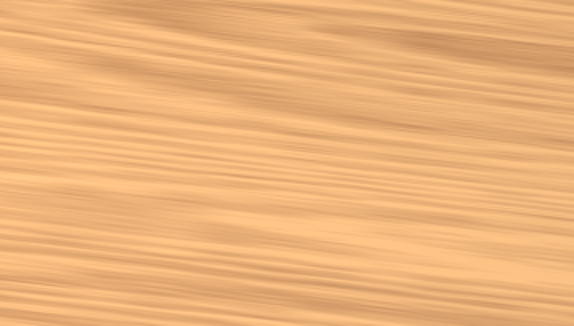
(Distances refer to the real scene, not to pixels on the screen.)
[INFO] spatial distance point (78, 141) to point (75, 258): 0.058 m
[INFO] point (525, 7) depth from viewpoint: 1.059 m
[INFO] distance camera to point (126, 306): 0.912 m
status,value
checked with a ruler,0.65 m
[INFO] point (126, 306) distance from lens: 0.65 m
